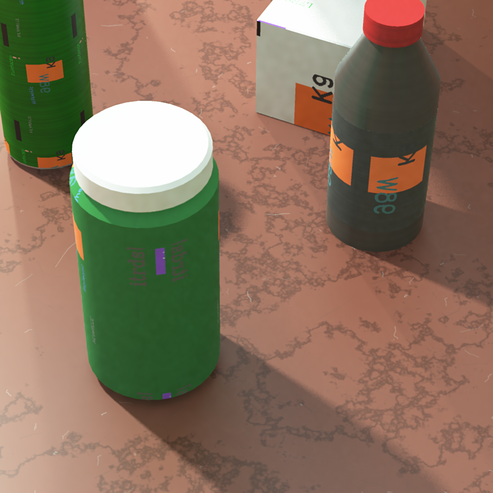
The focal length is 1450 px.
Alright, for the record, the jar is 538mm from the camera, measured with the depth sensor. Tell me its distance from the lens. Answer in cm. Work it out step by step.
Distance from the camera = 53.8 cm (as stated)
So the depth is 53.8 cm.
